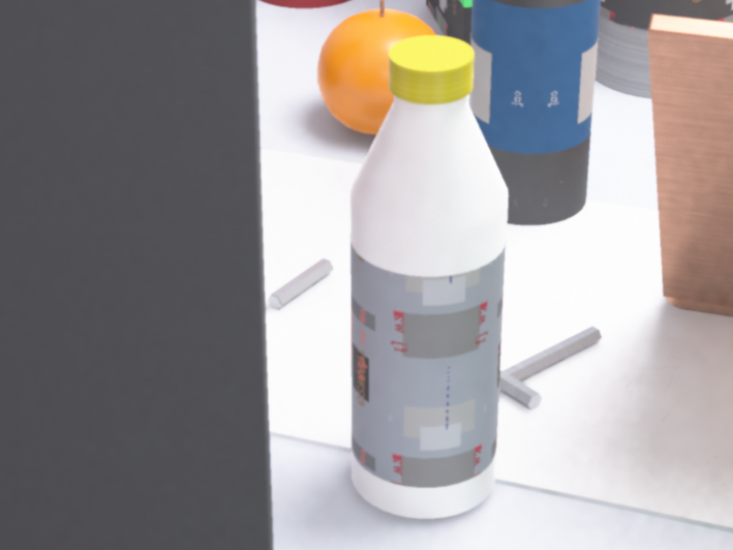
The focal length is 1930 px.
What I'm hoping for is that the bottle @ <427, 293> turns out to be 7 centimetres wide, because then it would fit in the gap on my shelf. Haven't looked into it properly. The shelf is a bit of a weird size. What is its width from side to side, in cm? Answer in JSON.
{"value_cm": 6}
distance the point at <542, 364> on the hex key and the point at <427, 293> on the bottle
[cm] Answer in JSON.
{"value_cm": 15}
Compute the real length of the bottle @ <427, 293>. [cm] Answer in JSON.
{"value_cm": 19}
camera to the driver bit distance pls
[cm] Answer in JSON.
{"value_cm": 90}
